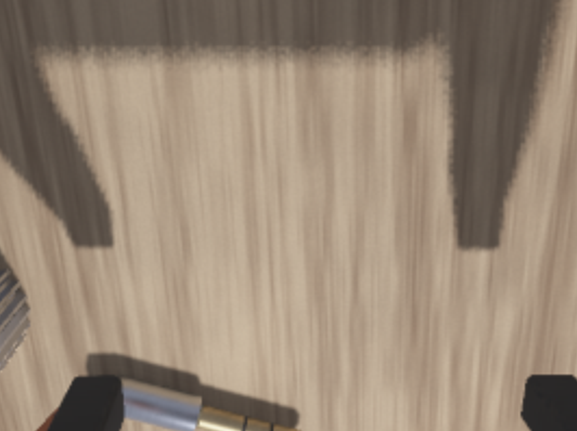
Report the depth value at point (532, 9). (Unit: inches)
5.2
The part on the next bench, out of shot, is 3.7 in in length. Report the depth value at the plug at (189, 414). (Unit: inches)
6.1
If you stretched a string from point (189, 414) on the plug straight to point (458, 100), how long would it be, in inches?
4.1
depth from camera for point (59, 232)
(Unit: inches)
5.7
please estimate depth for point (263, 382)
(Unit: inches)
6.4
